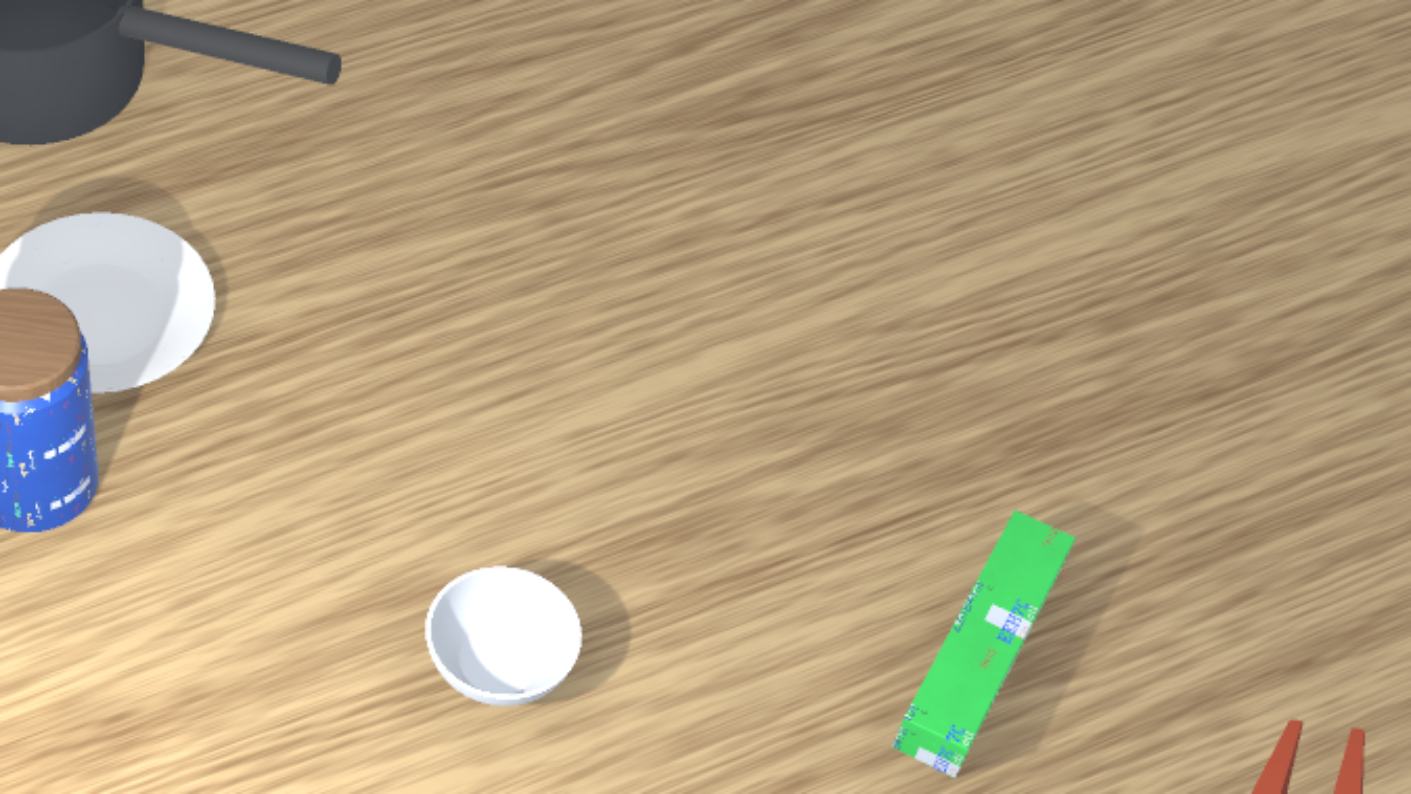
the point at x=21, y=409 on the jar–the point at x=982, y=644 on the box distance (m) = 0.62
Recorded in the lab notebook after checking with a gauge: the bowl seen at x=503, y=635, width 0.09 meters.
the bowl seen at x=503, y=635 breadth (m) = 0.09
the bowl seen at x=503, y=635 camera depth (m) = 1.57
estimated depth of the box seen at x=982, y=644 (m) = 1.54
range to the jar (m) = 1.5
